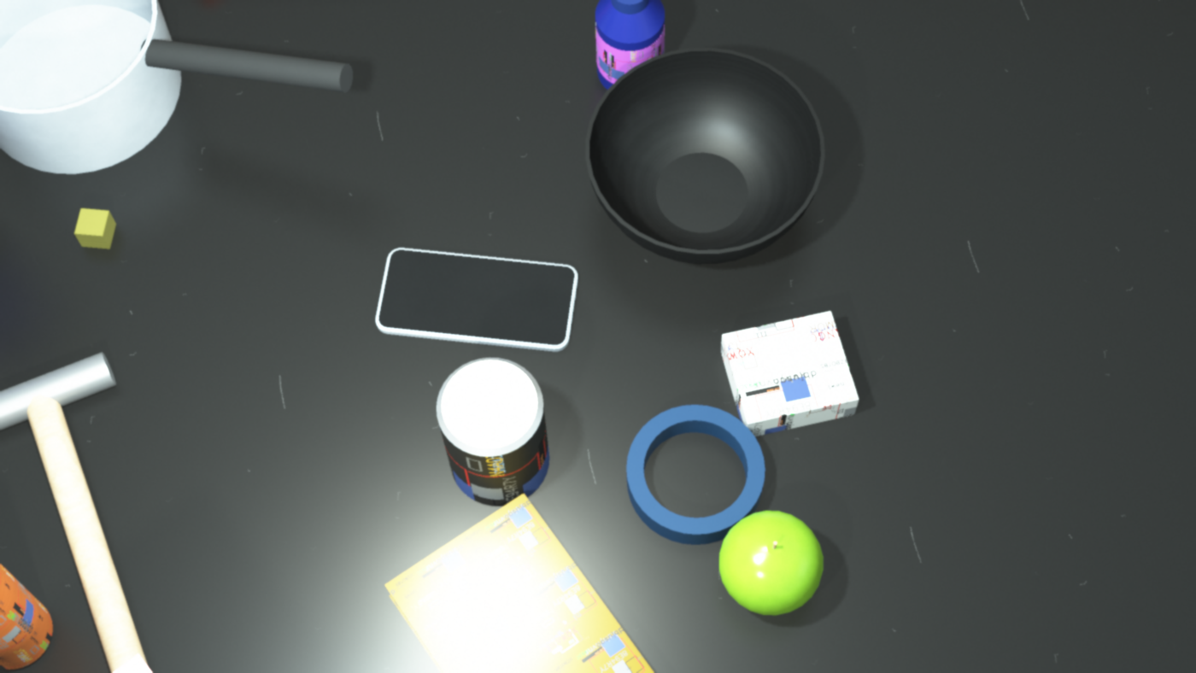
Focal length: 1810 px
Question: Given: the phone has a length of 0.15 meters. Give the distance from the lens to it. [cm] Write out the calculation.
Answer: True size = 15.0 cm (your figure)
Edges: (382, 289), (572, 309)
Size in the image = √((572 − 382)² + (309 − 289)²) = 191 px
Depth = focal length × true size / size in the image = 1810 × 15.0 / 191 = 142.1 cm
